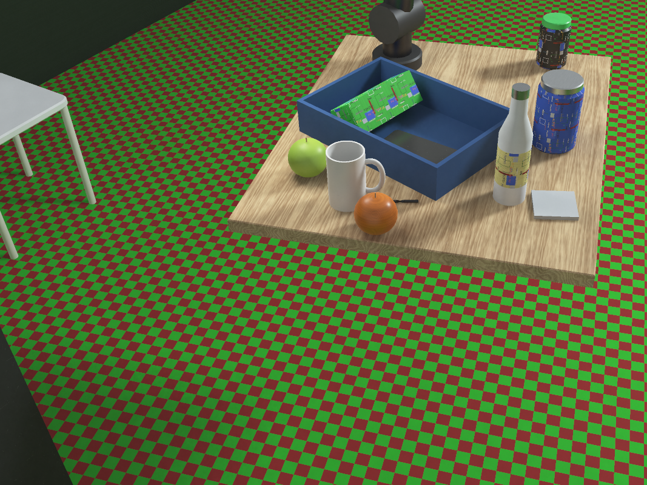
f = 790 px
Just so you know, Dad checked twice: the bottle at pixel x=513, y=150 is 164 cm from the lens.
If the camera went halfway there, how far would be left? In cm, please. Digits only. 82
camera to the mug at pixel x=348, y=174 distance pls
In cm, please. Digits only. 169
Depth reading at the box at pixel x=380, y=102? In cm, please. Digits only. 194
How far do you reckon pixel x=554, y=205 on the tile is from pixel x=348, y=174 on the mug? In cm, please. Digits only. 45
